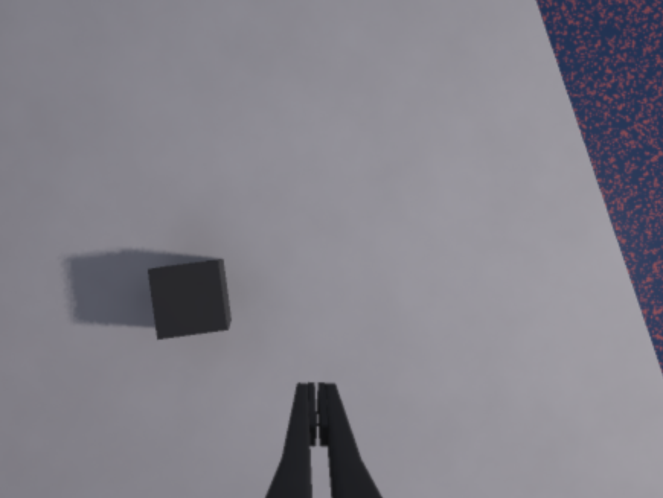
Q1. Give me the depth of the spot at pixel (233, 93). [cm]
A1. About 35.9 centimeters.

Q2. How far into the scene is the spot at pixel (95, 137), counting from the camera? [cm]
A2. About 34.3 centimeters.

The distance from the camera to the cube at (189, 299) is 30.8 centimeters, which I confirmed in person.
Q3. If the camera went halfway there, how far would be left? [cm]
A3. 15.4 centimeters.

